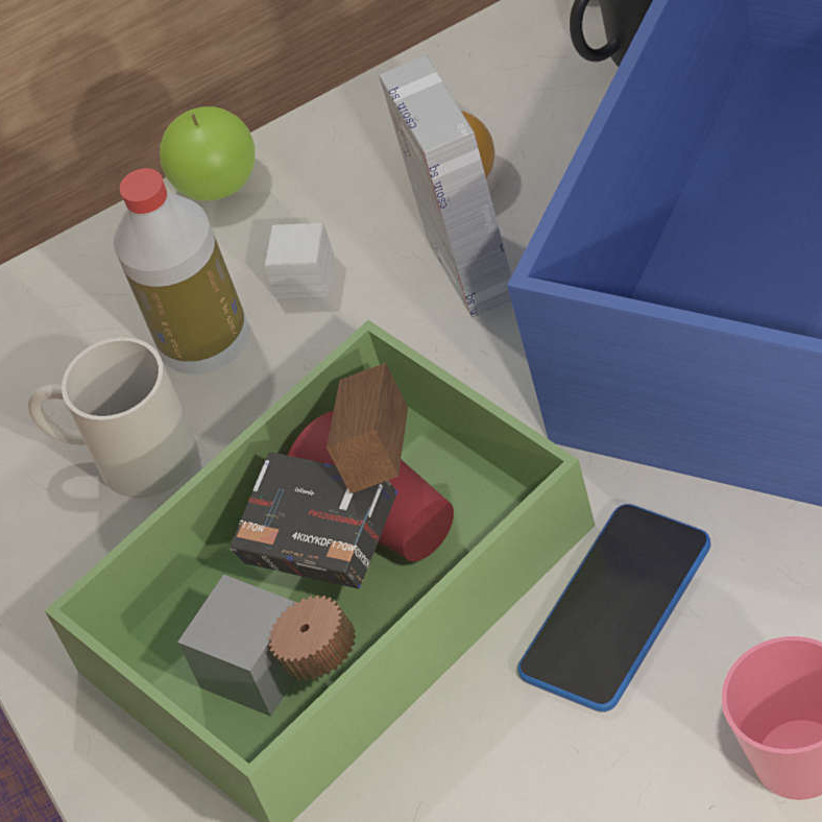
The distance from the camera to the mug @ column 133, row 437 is 1.88 meters.
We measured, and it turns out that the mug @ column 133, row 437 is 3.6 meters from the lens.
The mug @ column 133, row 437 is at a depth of 3.6 meters.
